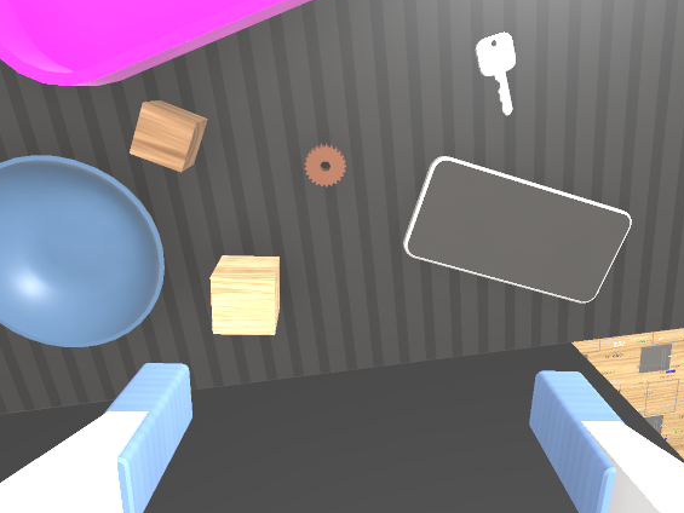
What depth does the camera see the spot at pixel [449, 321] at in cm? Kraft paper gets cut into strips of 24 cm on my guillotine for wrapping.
approx. 39.1 cm
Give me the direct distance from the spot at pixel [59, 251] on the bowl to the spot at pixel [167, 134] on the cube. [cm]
approx. 13 cm
